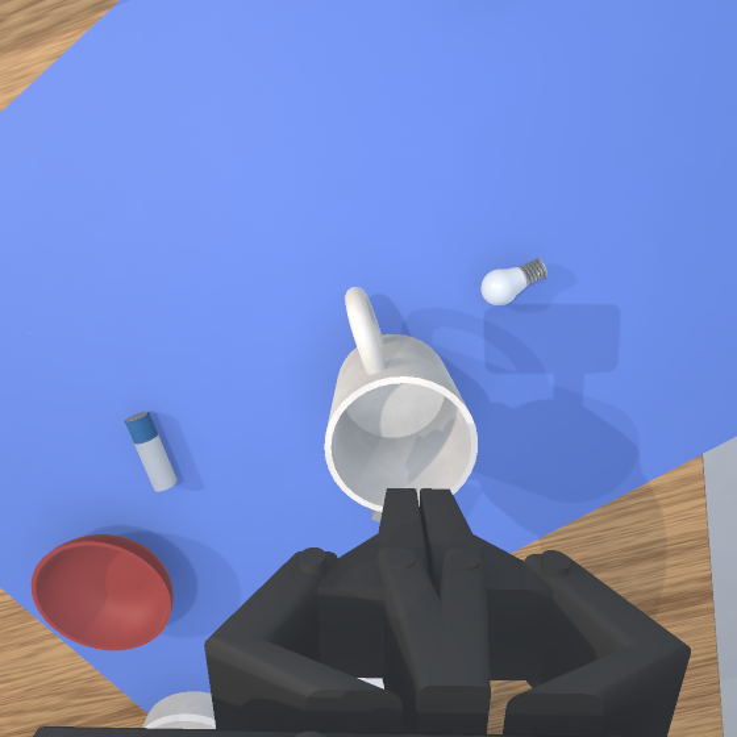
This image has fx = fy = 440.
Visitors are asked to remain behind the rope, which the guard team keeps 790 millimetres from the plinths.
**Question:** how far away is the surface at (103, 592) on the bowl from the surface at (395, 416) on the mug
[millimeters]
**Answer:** approximately 250 millimetres

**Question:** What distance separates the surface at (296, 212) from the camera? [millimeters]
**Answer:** approximately 240 millimetres

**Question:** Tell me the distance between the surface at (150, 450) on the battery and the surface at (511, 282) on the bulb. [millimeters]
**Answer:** approximately 234 millimetres

